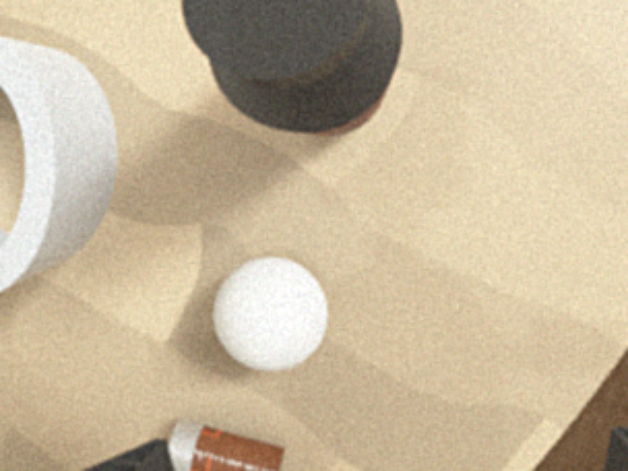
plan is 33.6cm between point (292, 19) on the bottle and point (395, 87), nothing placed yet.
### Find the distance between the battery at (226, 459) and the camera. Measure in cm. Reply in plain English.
Along the camera's viewing axis, the battery at (226, 459) is 20.3cm out.

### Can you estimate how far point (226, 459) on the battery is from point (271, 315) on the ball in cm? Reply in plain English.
A straight line from point (271, 315) on the ball to point (226, 459) on the battery would be 8.1cm long.

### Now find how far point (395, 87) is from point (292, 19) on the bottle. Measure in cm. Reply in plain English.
In the real scene, point (292, 19) on the bottle and point (395, 87) are separated by 12.5cm, point to point.

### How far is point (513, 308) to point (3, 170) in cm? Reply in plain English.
Measured point to point, point (513, 308) and point (3, 170) are 24.4cm apart.

